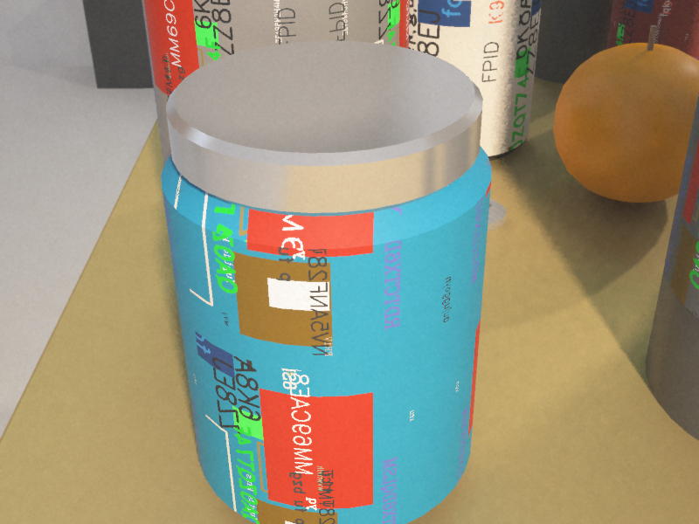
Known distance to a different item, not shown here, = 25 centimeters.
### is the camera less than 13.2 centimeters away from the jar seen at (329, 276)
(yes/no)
no

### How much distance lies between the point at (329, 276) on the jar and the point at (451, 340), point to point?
approx. 4.2 centimeters

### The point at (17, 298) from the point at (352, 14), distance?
approx. 190.1 centimeters

